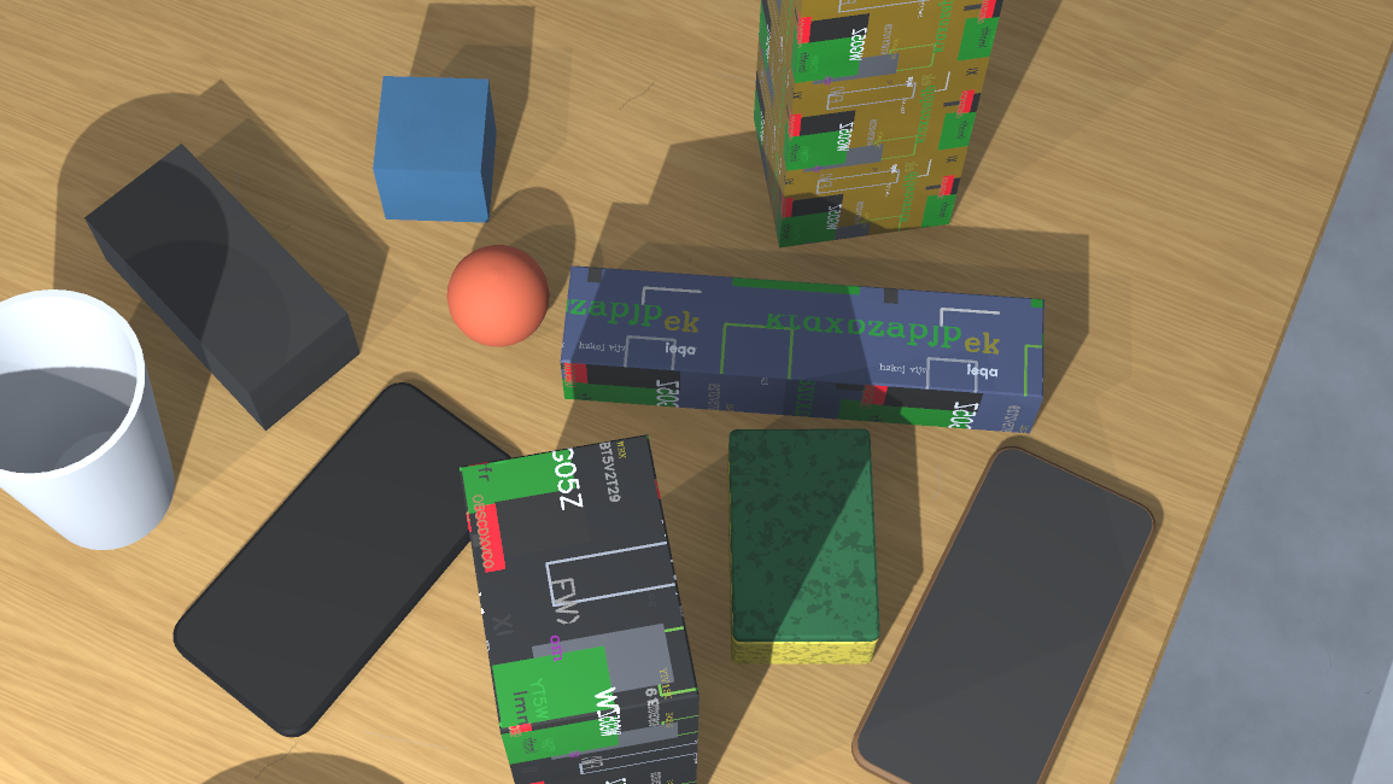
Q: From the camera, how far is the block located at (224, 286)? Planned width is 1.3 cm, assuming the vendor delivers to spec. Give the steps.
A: Real size ≈ 5.7 cm
Endpoints: (172, 331), (273, 237)
Apparent size = √((273 − 172)² + (331 − 237)²) = 138 px
Focal length ≈ 2200 px
Distance = focal length × real size ÷ apparent size = 2200 × 5.7 ÷ 138 = 90.9 cm
